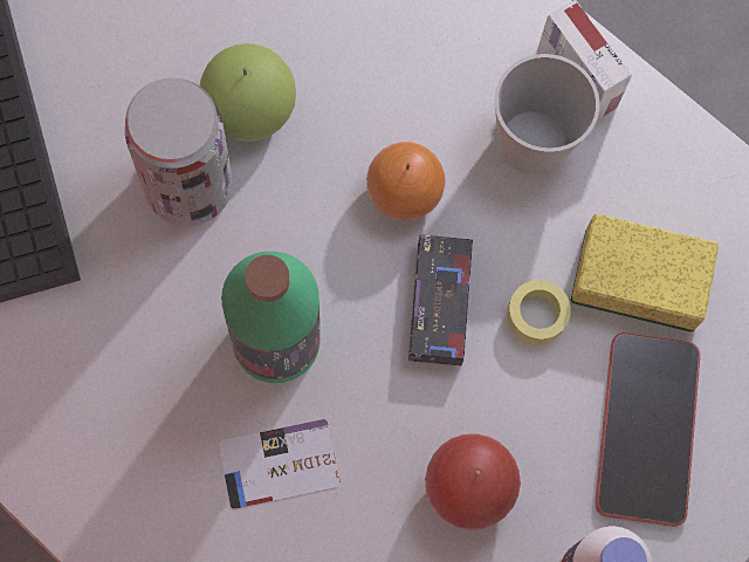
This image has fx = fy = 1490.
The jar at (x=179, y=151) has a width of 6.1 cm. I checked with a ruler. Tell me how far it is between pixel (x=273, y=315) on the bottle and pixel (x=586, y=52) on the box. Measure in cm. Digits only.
31.3
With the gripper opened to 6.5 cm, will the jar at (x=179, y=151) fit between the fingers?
Yes
